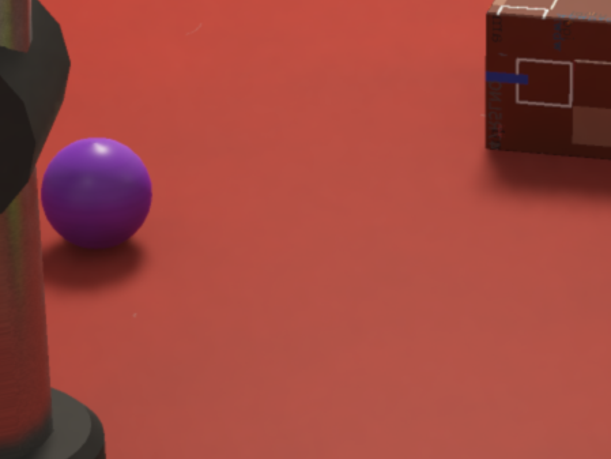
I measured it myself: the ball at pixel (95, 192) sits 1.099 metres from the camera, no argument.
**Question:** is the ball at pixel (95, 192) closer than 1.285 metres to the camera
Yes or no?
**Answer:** Yes

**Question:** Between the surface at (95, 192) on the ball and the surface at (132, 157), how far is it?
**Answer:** 0.023 metres

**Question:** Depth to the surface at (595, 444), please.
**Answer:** 0.975 metres

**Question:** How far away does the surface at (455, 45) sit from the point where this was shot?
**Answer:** 1.315 metres

